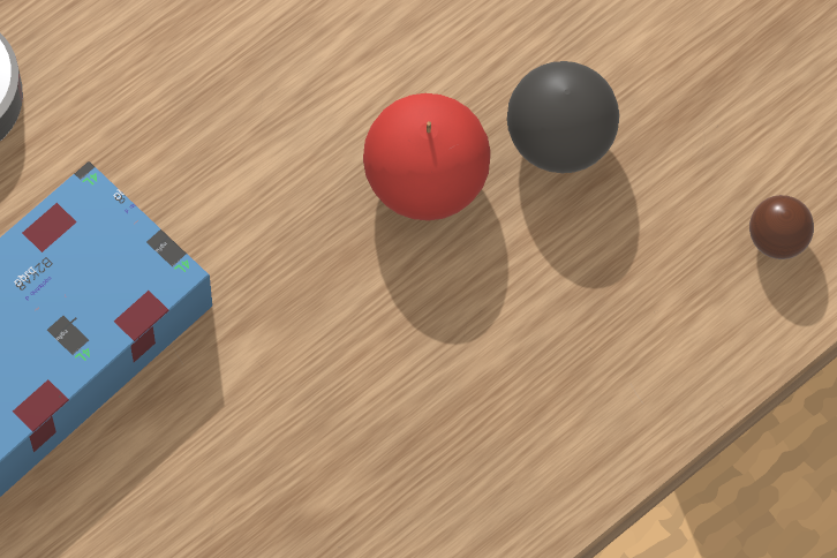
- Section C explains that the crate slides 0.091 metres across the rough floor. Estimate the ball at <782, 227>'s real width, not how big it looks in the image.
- ~0.04 metres
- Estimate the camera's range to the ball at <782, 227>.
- ~1.7 metres
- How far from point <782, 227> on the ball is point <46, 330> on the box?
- ~0.43 metres
